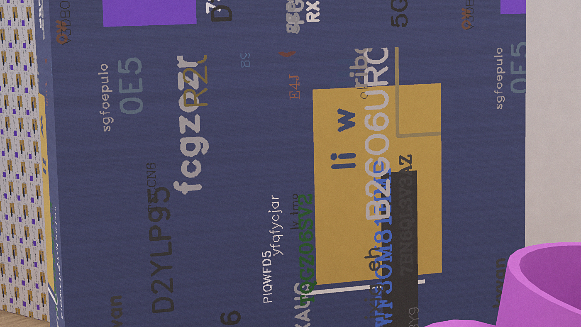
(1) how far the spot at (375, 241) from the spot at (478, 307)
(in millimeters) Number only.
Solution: 63
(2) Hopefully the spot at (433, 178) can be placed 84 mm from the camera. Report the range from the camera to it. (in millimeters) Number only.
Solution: 570
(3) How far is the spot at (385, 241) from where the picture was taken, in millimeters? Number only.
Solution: 567
